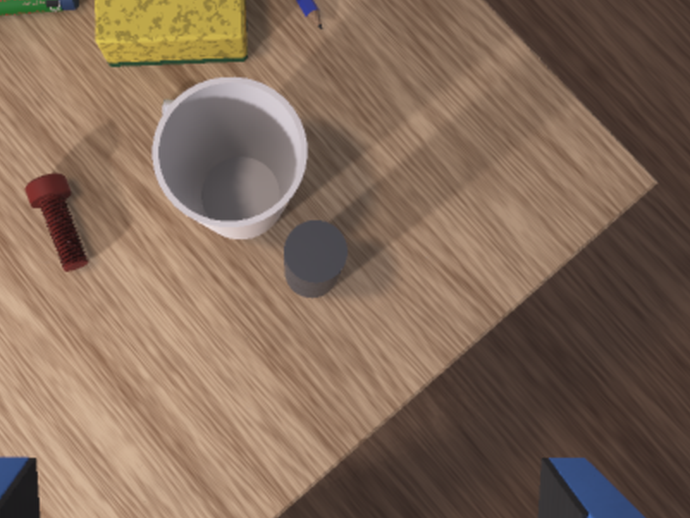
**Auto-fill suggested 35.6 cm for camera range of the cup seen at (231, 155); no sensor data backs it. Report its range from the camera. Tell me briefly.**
About 49.8 cm from the camera.

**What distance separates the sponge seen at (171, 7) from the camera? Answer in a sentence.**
That's 47.7 cm.

